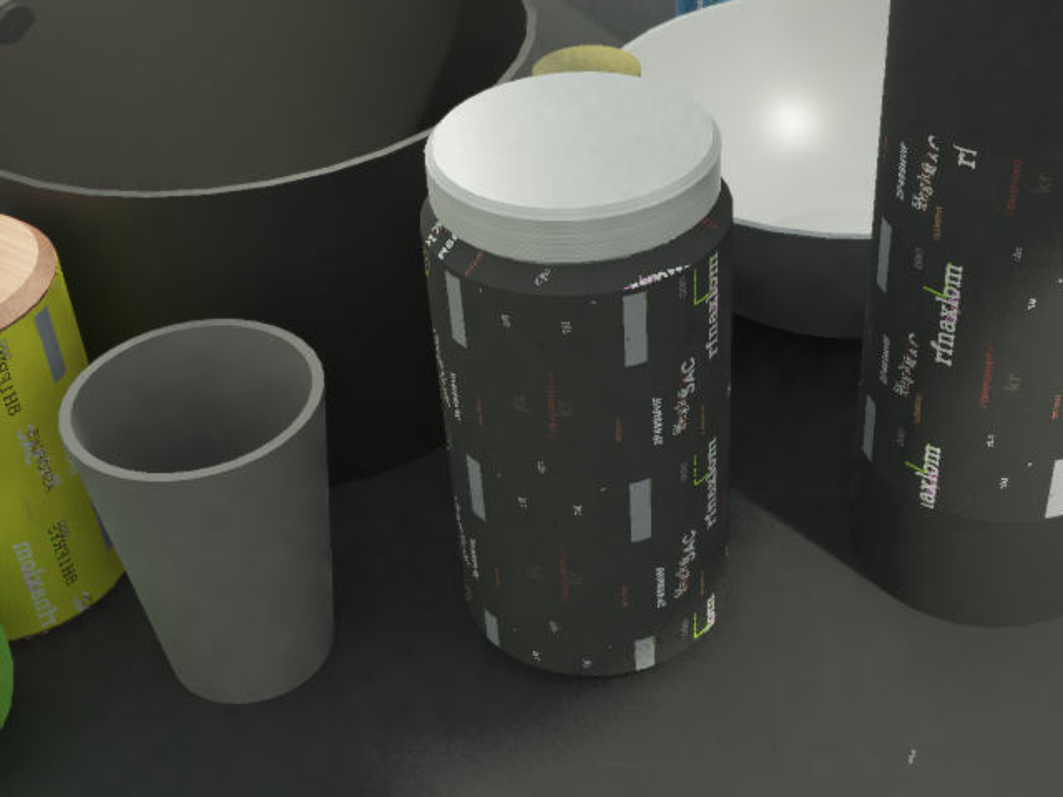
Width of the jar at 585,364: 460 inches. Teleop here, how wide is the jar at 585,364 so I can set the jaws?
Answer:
I think there's been a mix-up: it looks like 2.9 inches, not 460 inches.
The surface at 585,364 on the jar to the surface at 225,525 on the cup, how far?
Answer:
I get 3.9 inches.
